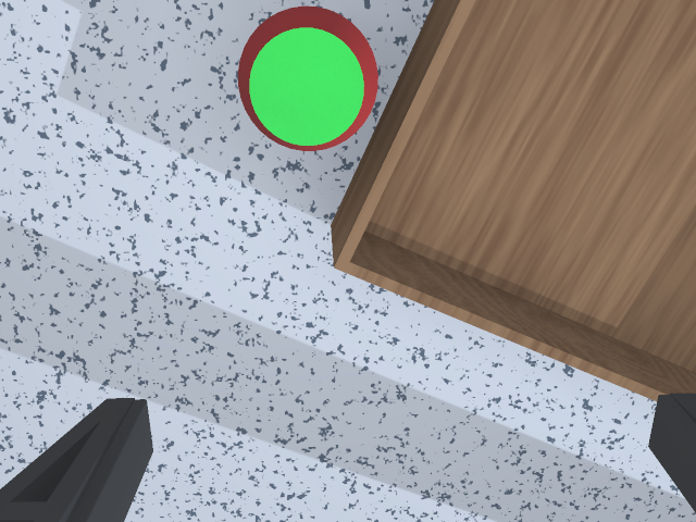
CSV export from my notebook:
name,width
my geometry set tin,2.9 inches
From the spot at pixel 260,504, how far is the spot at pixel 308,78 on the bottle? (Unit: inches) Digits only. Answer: 9.2
